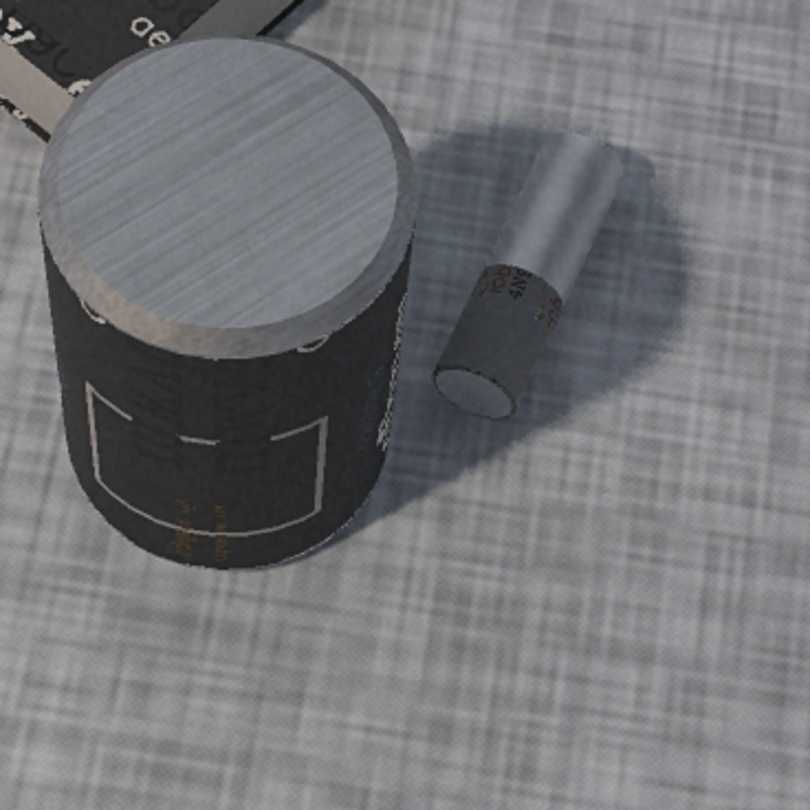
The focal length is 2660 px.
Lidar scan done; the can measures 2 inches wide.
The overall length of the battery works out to 2 inches.
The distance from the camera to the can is 14 inches.
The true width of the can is 2 inches.
